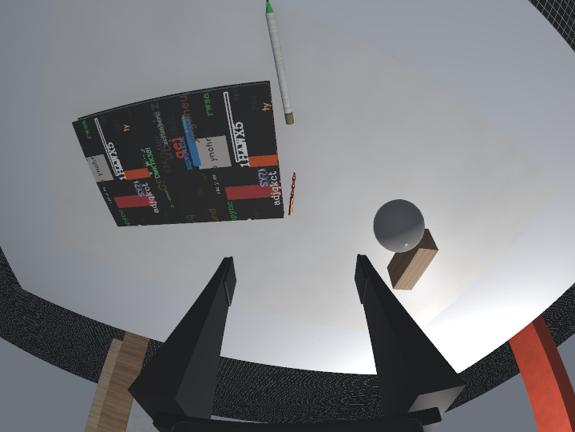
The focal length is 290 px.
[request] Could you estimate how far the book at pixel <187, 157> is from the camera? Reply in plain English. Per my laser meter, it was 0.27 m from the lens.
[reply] Using the given value, 0.27 m.
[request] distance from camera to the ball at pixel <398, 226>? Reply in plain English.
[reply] 0.273 m.
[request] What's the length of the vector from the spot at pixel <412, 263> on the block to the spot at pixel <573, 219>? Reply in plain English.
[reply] Straight line: 0.341 m.
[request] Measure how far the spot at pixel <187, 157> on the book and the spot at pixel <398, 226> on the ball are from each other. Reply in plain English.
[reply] 0.218 m
